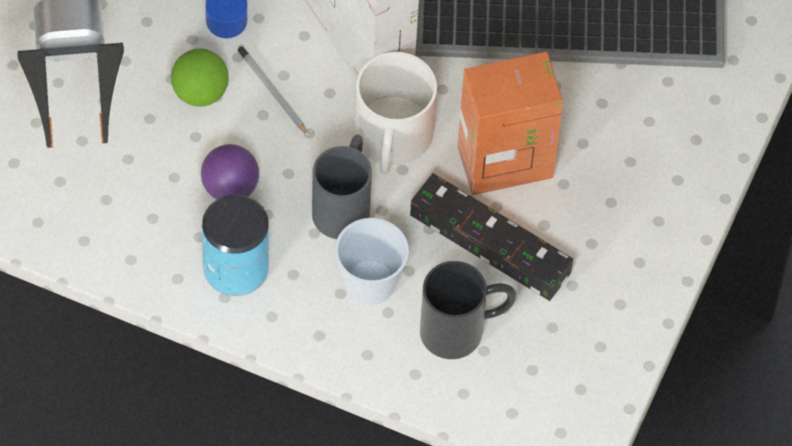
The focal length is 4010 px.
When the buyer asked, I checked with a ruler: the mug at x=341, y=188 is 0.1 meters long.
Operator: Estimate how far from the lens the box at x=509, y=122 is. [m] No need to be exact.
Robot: 4.5 meters
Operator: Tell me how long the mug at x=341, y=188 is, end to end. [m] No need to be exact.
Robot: 0.1 meters
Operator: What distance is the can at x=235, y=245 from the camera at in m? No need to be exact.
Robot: 4.5 meters
